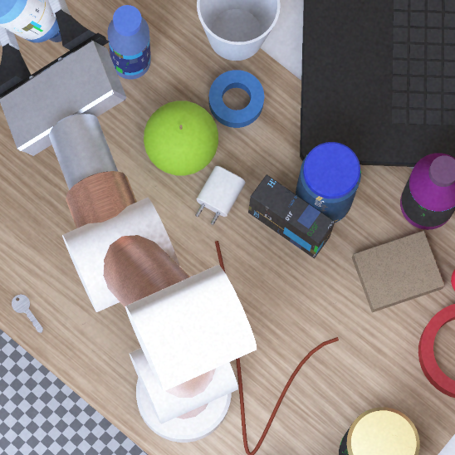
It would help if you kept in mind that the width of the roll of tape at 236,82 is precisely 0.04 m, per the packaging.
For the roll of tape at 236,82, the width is 0.04 m.
